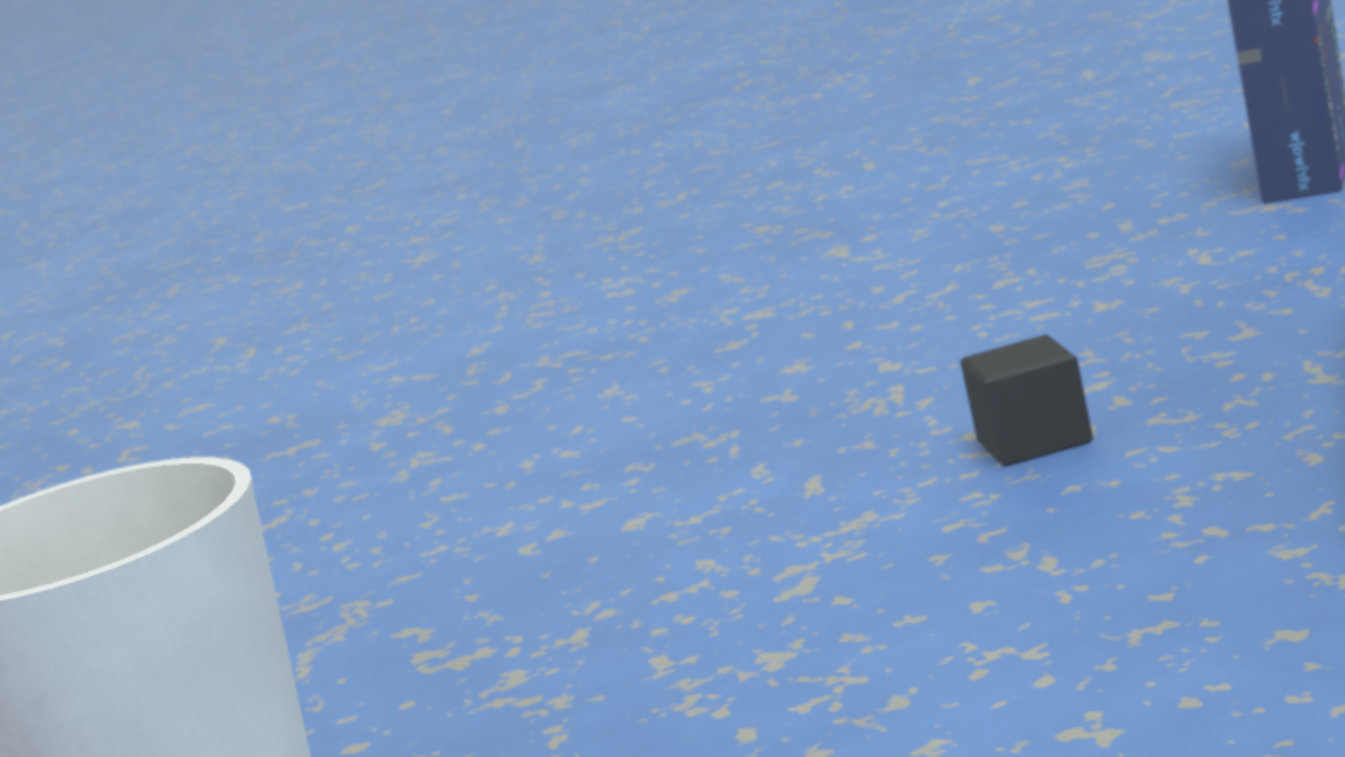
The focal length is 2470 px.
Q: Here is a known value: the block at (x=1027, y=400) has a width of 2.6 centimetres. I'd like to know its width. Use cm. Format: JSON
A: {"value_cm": 2.6}
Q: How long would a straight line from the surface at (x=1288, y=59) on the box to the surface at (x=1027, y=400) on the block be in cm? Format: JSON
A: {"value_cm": 20.5}
